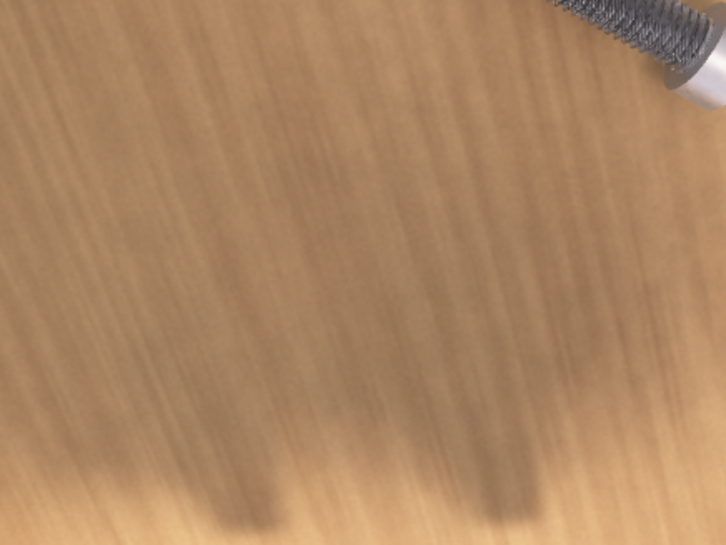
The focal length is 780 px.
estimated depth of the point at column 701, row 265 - 4.5 inches
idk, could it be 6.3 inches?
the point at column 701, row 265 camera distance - 4.5 inches
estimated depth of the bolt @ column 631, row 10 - 3.7 inches
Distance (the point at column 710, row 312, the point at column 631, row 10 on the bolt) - 1.9 inches
